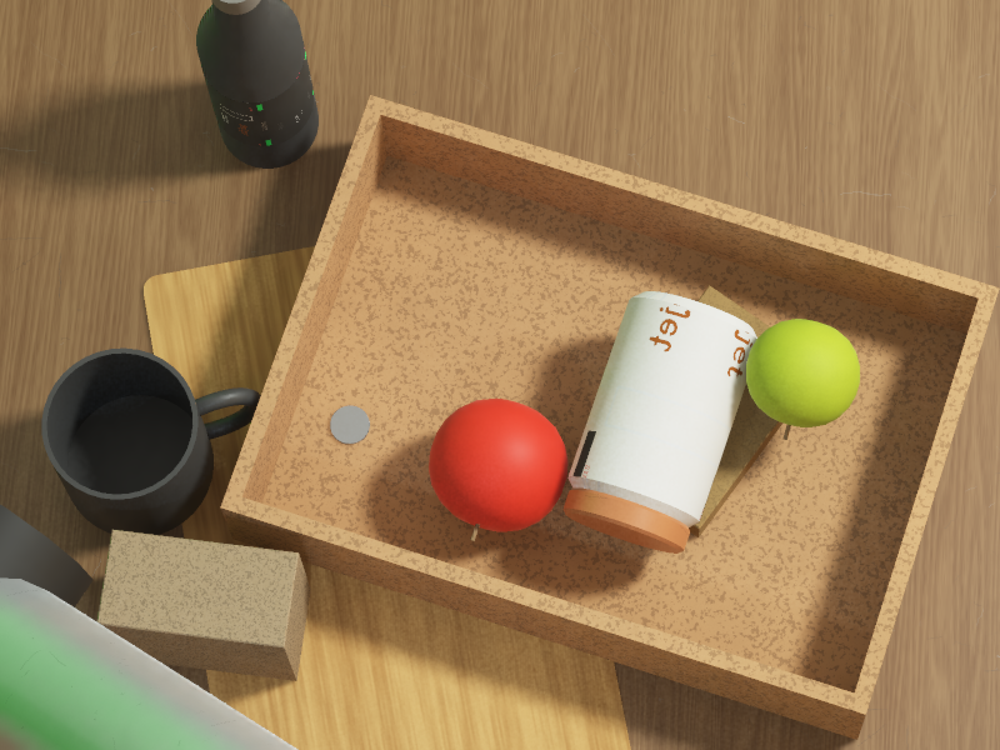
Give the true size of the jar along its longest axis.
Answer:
Approximately 0.14m.
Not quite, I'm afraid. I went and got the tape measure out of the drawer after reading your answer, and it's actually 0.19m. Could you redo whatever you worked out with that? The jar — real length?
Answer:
0.19m, going by the figure you gave.
